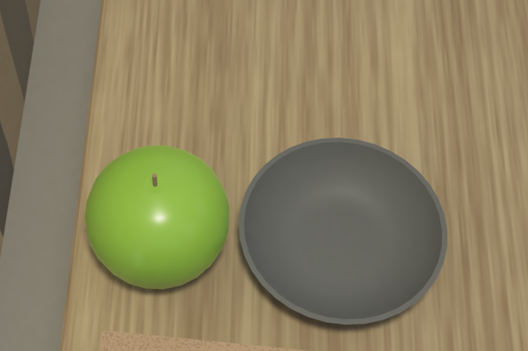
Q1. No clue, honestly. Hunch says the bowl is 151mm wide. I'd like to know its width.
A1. Something like 118mm.

